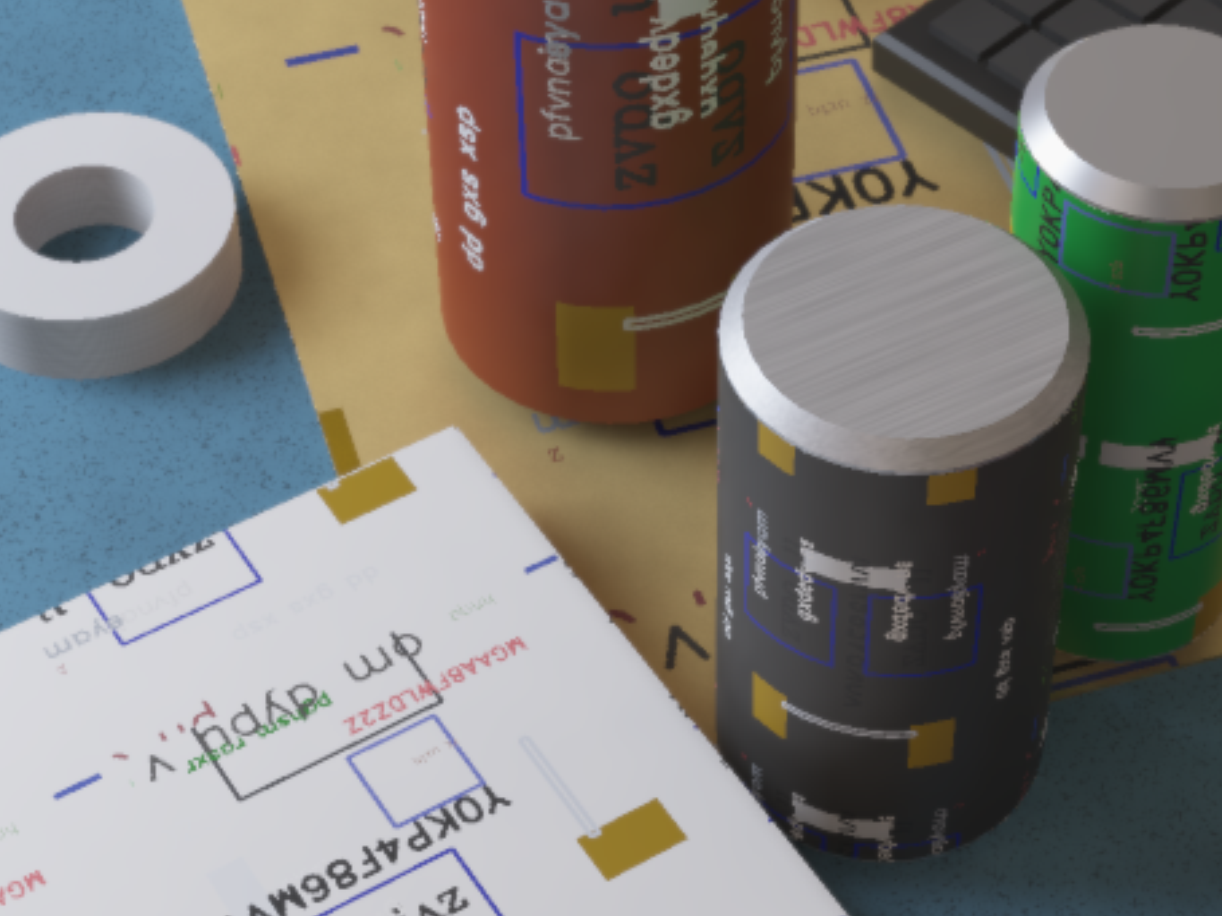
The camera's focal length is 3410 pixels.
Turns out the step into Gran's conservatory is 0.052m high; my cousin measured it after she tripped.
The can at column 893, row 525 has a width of 0.064m.
